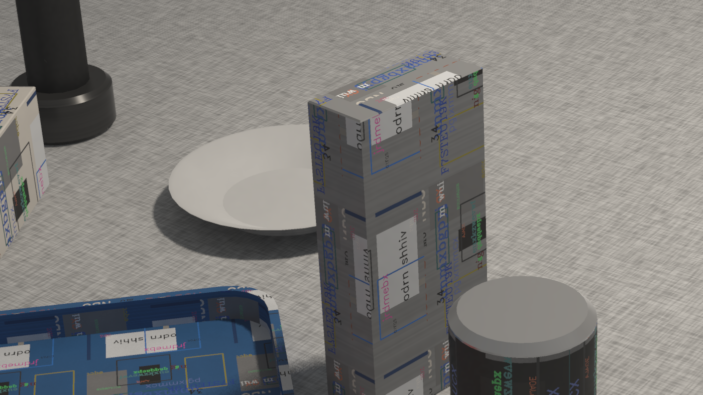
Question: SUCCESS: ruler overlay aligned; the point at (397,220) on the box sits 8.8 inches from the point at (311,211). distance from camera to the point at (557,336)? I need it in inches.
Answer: 26.1 inches.

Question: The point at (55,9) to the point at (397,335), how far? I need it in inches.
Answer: 14.9 inches.

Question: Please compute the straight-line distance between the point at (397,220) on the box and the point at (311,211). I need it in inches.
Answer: 8.8 inches.

